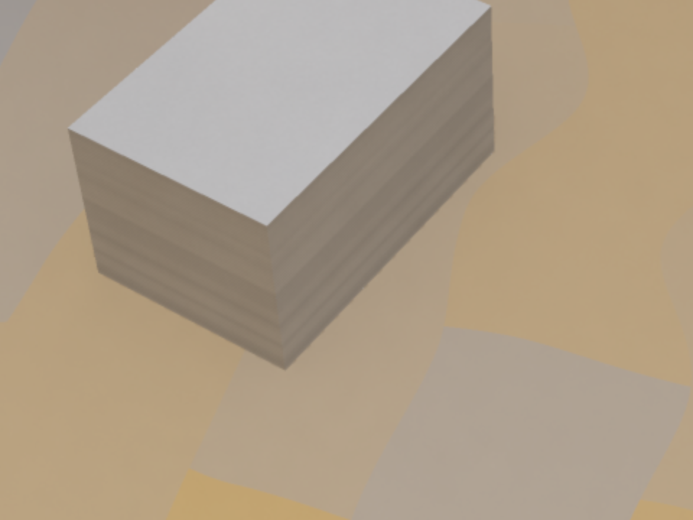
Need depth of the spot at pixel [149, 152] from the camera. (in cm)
32.8 cm
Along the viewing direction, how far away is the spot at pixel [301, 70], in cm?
33.9 cm
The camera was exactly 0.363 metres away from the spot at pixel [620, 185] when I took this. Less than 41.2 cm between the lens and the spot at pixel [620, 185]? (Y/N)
Y
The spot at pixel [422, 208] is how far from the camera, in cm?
35.6 cm
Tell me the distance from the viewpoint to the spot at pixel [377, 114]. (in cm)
33.1 cm
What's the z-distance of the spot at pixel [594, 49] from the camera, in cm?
38.7 cm
